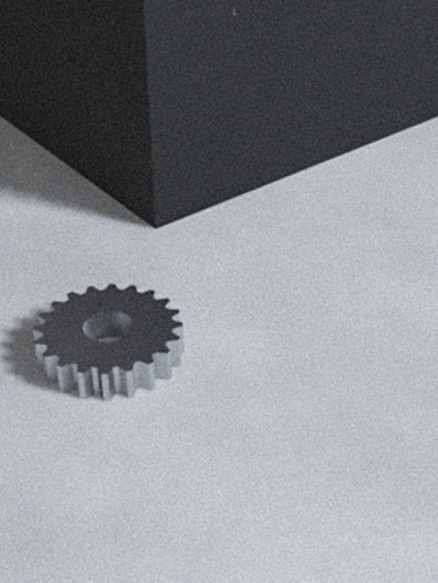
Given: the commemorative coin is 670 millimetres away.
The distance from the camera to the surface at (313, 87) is 299 millimetres.
